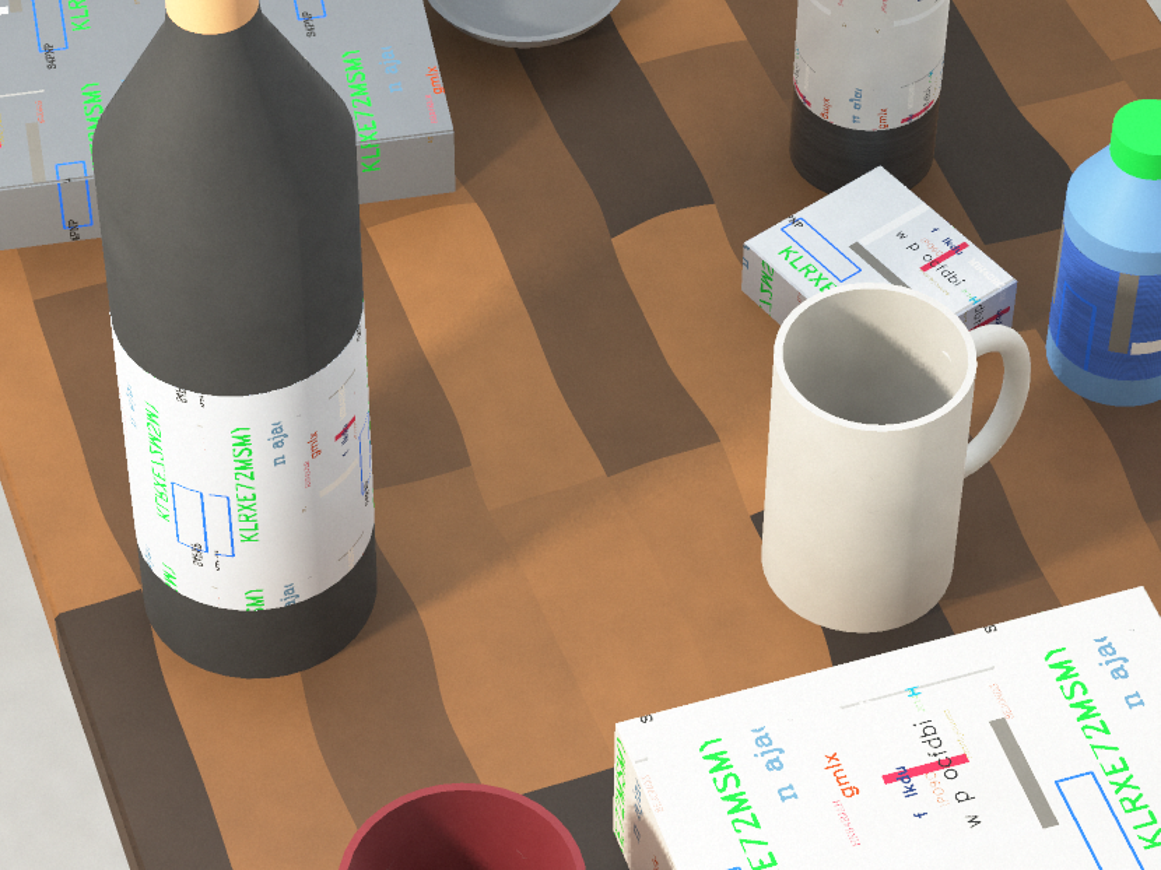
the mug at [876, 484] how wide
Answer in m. 0.08 metres
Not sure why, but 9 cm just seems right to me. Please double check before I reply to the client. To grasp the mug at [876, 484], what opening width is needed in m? 0.08 metres
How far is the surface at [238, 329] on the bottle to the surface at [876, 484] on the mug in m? 0.24 metres
